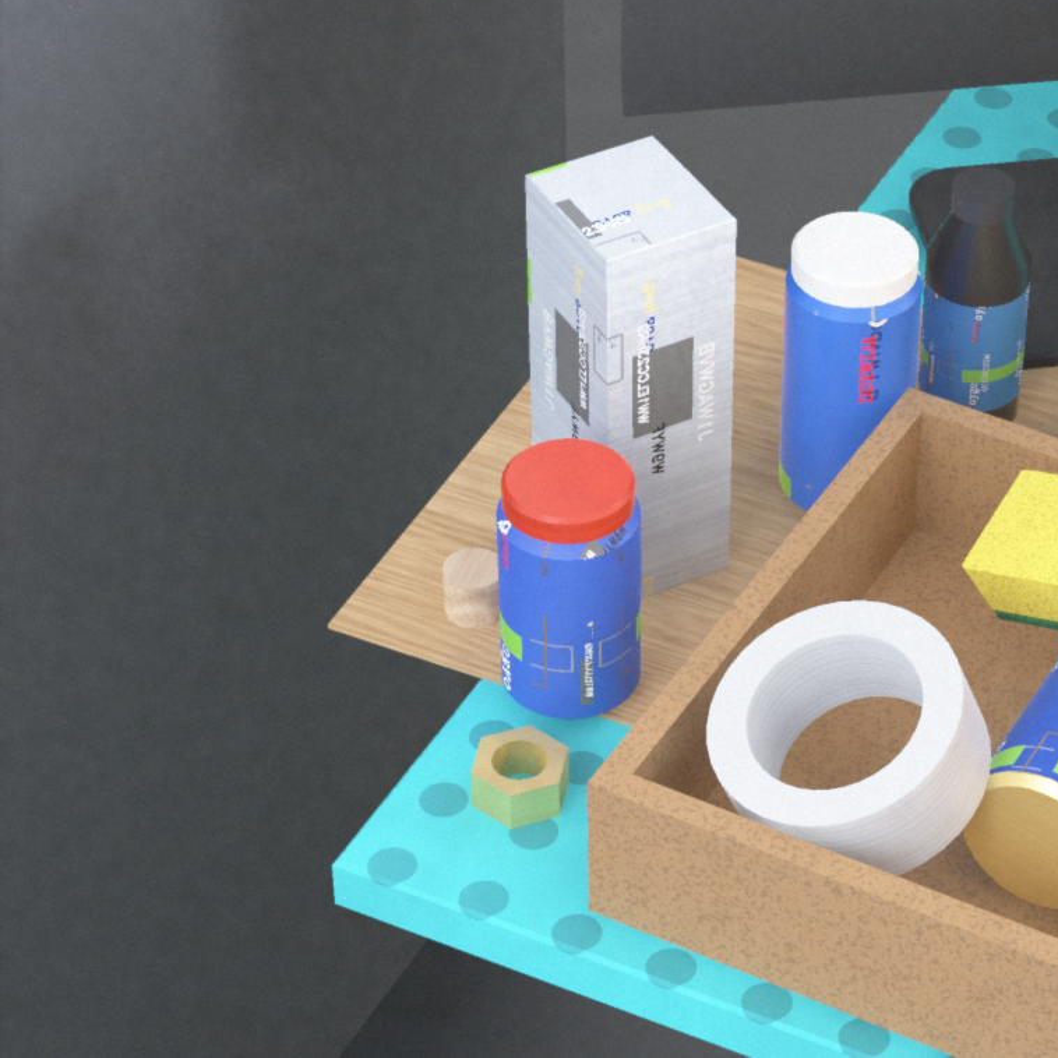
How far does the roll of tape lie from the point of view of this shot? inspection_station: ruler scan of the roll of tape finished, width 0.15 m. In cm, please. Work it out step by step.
Actual size = 15.0 cm (as stated)
Endpoints: (725, 675), (988, 776)
Size in the image = √((988 - 725)² + (776 - 675)²) = 282 px
Focal length ≈ 3610 px
Distance from the camera = focal length × actual size / size in the image = 3610 × 15.0 / 282 = 192.0 cm
